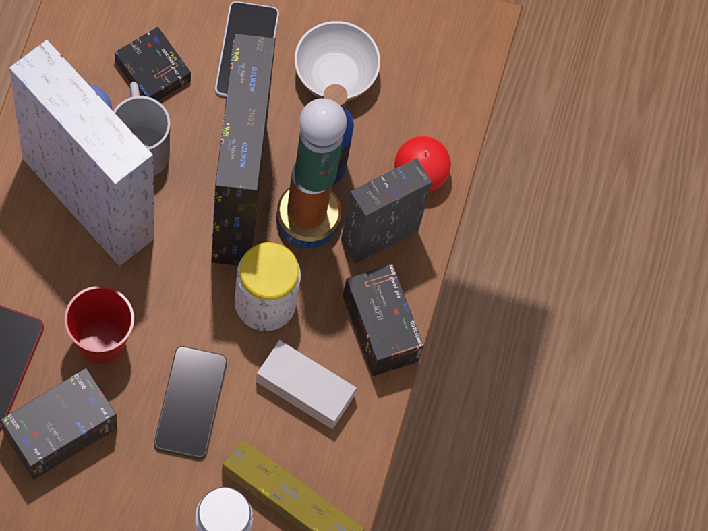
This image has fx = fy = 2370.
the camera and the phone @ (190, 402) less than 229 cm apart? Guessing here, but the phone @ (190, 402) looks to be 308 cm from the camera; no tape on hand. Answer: nope
